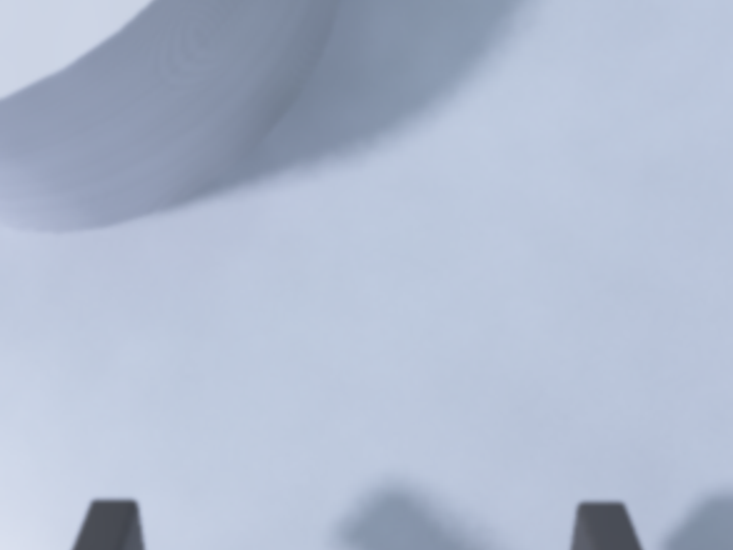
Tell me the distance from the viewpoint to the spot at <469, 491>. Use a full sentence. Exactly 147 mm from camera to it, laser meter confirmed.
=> Seen from the camera, the spot at <469, 491> lies at a depth of 147 mm.
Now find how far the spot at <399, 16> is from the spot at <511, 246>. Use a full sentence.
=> In the real scene, the spot at <511, 246> and the spot at <399, 16> are separated by 54 mm, point to point.
